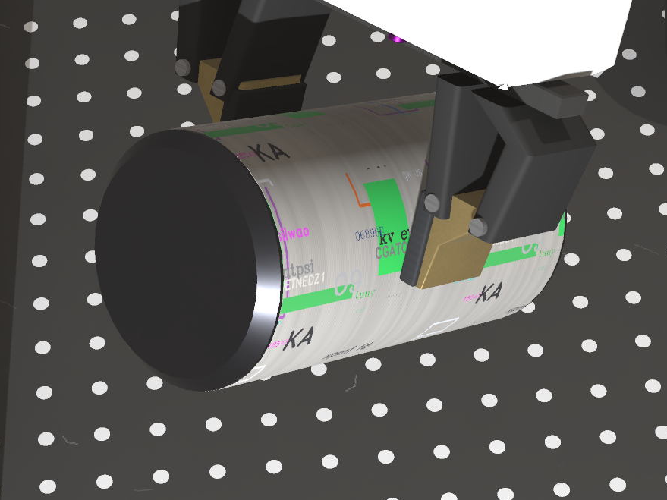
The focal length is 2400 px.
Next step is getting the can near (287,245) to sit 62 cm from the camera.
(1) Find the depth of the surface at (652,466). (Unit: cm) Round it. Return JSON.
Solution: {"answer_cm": 90}
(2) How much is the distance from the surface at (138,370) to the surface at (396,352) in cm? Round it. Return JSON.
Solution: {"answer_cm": 10}
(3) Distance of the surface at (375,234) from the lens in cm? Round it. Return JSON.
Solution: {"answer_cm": 60}
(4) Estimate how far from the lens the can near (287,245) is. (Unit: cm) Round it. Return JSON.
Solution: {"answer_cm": 58}
